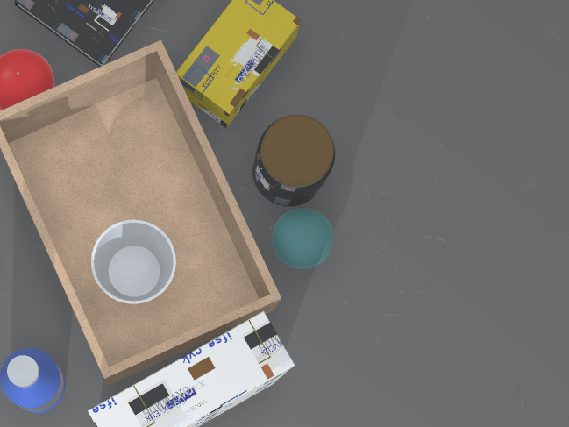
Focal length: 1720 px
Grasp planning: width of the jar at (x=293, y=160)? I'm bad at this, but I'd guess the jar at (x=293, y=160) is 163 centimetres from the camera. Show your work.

Depth ≈ 178.9 cm
Opposite edges: (257, 148), (329, 172)
Size in the image = √((329 - 257)² + (172 - 148)²) = 76 px
Real size = depth × size in the image / focal length = 178.9 × 76 / 1720 = 7.9 cm
